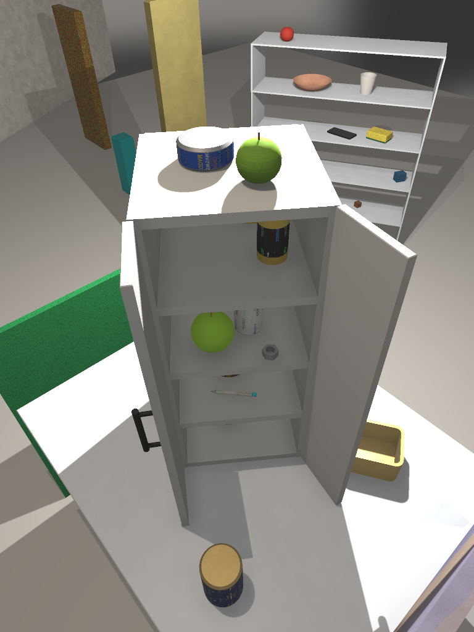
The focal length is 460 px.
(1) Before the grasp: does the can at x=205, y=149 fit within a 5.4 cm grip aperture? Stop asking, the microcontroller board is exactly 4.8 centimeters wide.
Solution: No.
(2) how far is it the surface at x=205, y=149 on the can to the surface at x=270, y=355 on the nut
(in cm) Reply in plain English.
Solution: Going straight from the surface at x=205, y=149 on the can to the surface at x=270, y=355 on the nut covers 36 cm.
